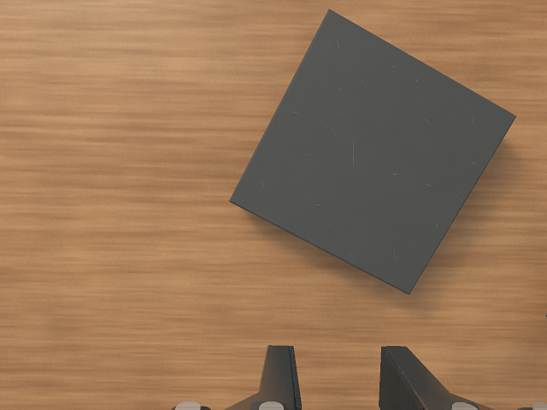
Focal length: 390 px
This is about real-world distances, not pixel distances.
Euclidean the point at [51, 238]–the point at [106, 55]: 8.6 centimeters
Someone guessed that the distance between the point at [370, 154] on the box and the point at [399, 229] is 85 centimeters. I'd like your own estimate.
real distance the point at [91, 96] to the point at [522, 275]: 21.2 centimeters
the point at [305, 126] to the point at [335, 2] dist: 5.9 centimeters
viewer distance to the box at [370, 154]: 15.6 centimeters
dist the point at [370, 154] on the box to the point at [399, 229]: 3.3 centimeters
